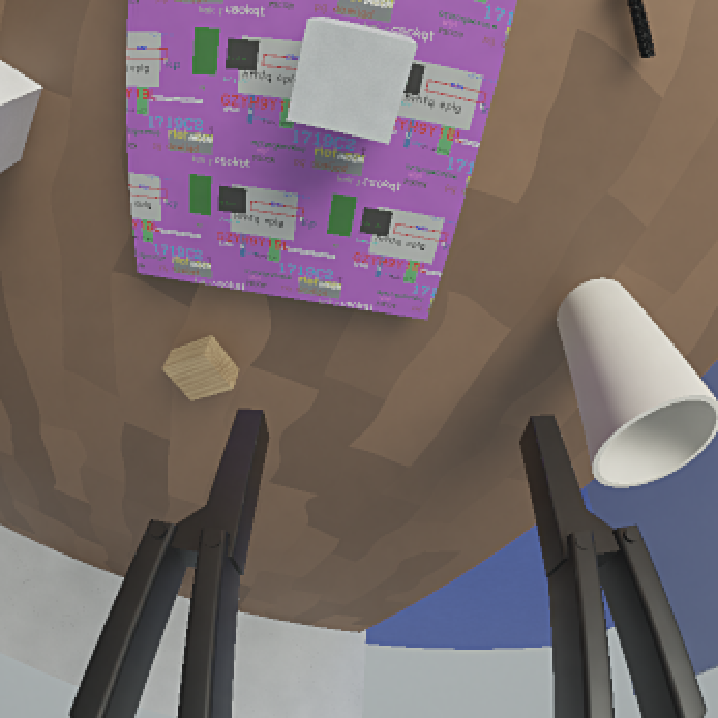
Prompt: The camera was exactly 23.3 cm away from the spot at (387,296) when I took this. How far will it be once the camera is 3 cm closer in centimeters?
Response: 20.3 cm

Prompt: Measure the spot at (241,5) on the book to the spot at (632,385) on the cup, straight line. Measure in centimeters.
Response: ~22.2 cm

